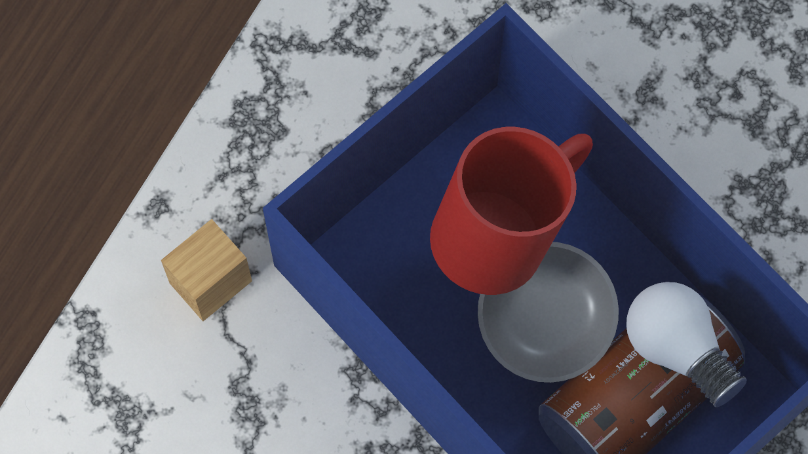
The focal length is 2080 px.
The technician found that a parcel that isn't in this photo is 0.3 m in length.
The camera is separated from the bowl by 1.3 m.
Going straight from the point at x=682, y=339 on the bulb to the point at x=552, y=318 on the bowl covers 0.1 m.
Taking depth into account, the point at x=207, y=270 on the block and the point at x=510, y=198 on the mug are 0.2 m apart.
